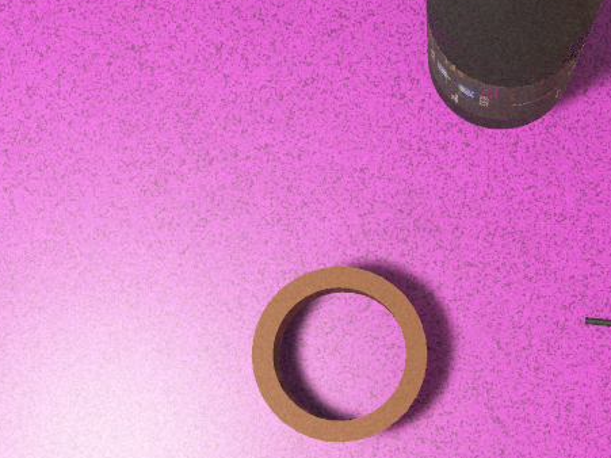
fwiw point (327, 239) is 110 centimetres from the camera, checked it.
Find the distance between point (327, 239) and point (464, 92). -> Roughly 14 centimetres
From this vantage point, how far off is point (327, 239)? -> 110 centimetres
